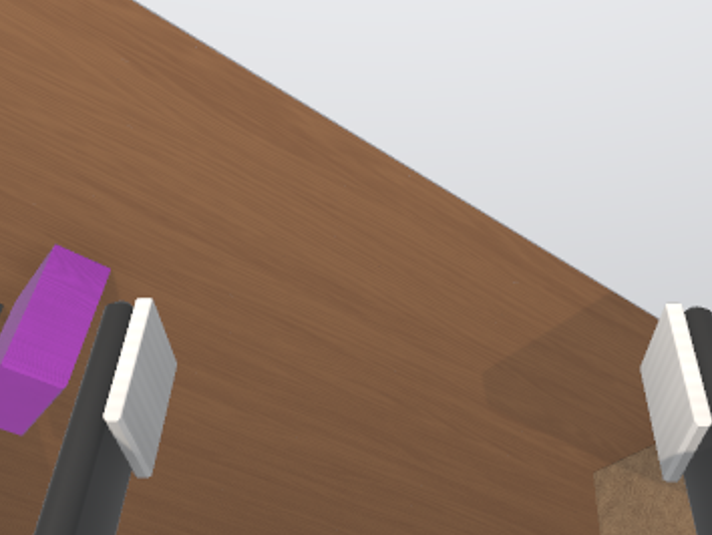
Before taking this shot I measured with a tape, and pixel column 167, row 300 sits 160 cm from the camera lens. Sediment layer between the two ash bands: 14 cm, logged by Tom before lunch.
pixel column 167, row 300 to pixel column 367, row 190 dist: 50 cm.
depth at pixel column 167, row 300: 160 cm.
